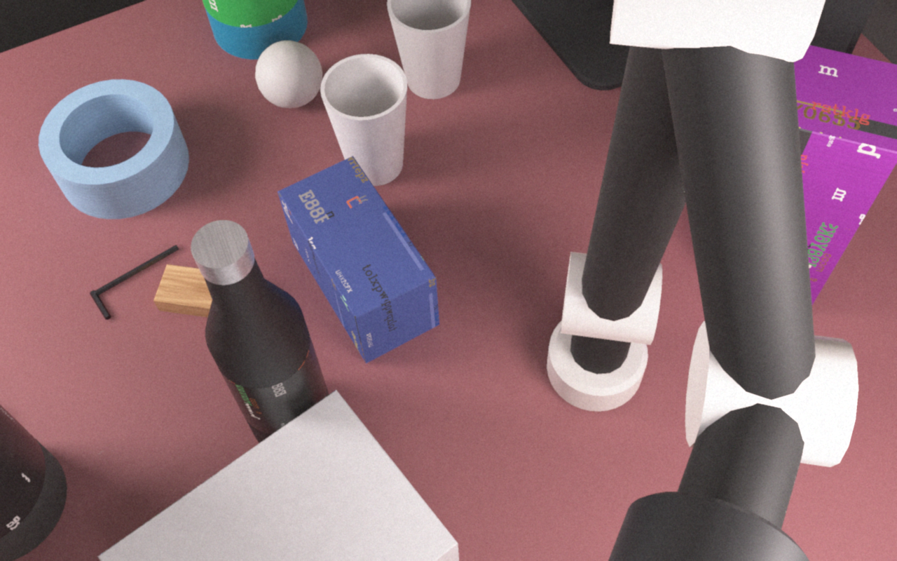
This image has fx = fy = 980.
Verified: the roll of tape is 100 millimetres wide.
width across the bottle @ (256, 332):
56 millimetres
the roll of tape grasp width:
100 millimetres
